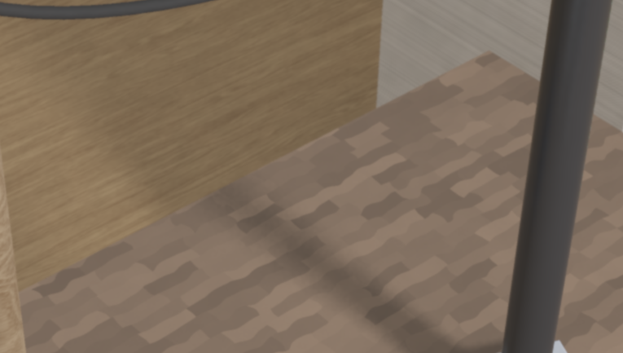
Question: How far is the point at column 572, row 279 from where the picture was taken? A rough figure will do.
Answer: 33 inches.

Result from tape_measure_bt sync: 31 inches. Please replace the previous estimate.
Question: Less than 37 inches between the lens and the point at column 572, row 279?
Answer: Yes.

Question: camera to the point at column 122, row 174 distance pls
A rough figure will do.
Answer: 88 inches.

